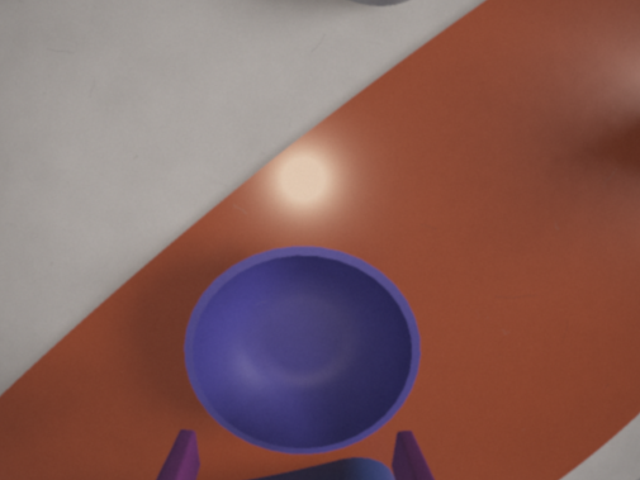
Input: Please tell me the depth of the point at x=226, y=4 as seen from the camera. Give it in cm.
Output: Roughly 14.5 centimeters.
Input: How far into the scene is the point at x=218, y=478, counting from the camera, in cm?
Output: Roughly 18.6 centimeters.
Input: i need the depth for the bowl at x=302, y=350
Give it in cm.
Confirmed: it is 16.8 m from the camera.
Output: That 16.8 m doesn't fit this picture. I'd estimate 16.8 centimeters.
